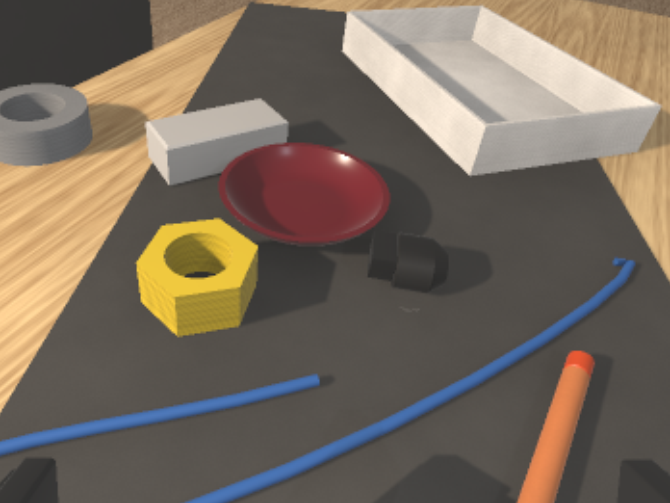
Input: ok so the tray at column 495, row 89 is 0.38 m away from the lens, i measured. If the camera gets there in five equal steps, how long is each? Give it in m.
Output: 0.076 m
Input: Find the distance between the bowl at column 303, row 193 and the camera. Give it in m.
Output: 0.262 m
